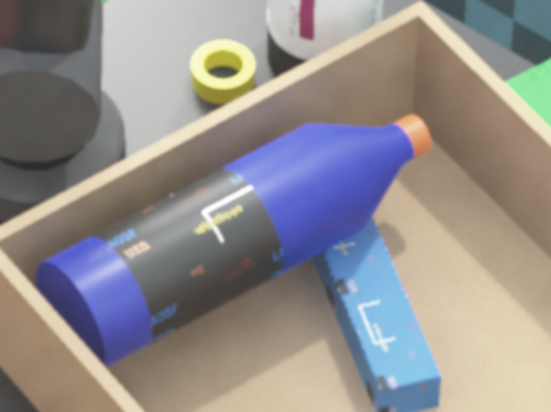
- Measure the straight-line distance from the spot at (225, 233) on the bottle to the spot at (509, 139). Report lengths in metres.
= 0.25
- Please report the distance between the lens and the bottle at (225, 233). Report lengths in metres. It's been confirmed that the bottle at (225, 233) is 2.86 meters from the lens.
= 2.86
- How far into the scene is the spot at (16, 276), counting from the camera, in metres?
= 2.84
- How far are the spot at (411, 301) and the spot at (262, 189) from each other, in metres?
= 0.16
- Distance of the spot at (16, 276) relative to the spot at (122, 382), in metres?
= 0.13
